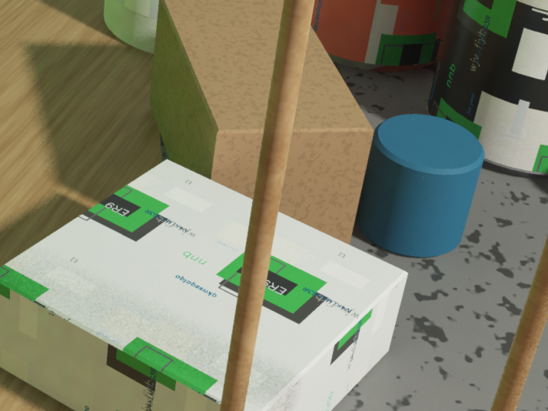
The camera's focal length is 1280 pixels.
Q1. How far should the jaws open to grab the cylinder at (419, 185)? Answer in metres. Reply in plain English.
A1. The cylinder at (419, 185) has a width of 0.035 m.

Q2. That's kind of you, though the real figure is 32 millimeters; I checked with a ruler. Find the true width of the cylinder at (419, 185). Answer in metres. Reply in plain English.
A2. The span of the cylinder at (419, 185) from edge to edge is 0.032 m.

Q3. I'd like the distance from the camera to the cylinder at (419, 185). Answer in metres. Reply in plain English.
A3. Relative to the camera, the cylinder at (419, 185) sits at a depth of 0.366 m.

